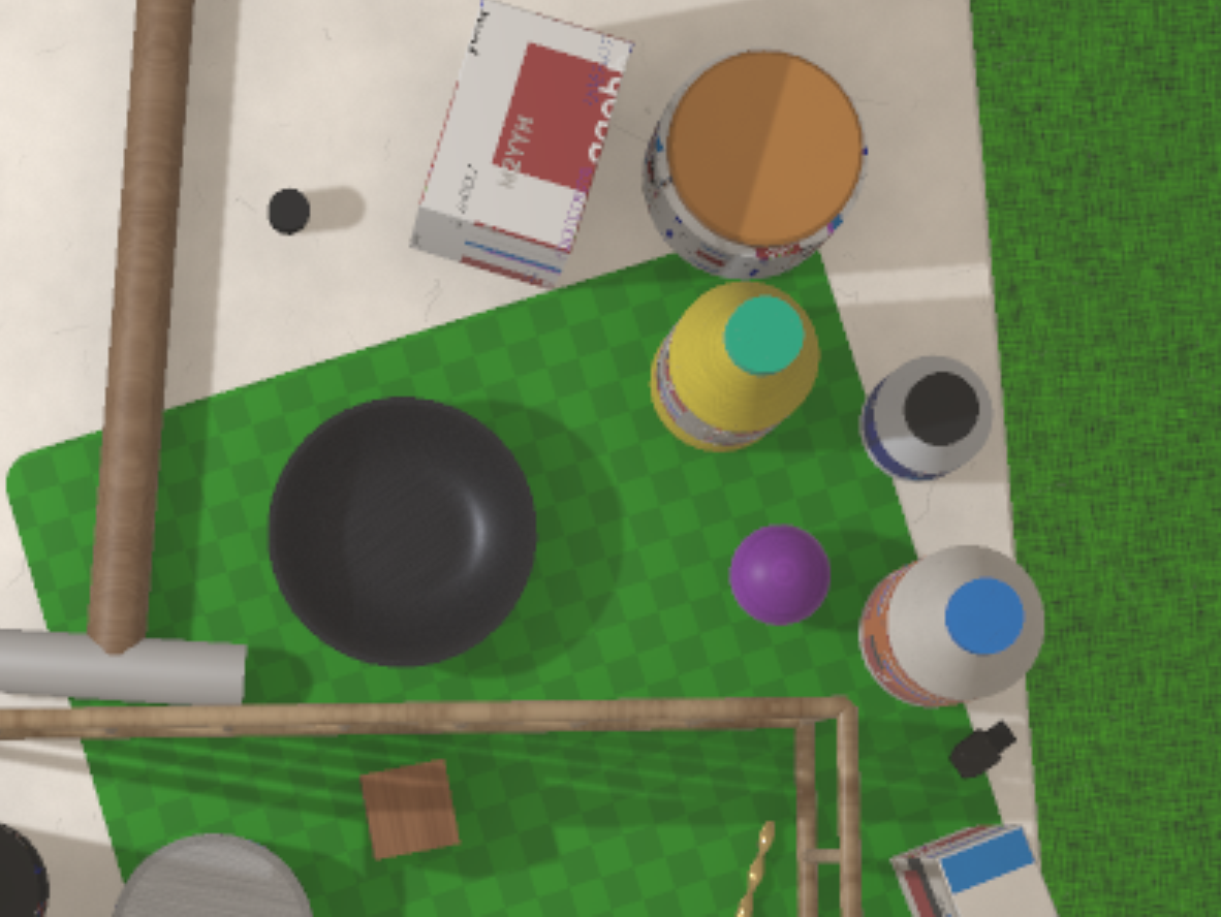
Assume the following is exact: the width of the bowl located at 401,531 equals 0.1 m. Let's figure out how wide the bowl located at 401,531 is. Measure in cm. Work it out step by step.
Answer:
Physical span = 10.0 cm (your figure)
No estimate is needed, so the answer is 10.0 cm.
